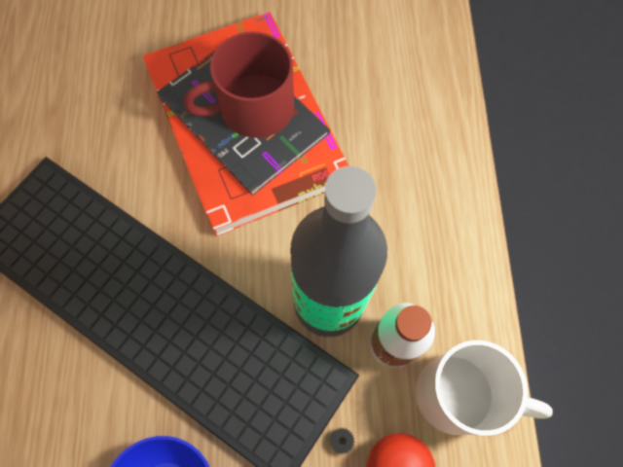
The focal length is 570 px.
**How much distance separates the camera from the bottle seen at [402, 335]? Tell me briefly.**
Roughly 48.6 centimeters from the viewpoint.

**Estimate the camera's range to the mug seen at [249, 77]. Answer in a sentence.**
I'd estimate 66.9 centimeters.

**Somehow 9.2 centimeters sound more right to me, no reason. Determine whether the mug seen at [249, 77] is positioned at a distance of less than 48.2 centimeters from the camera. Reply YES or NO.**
NO

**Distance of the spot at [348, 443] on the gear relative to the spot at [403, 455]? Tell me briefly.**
roughly 6.6 centimeters

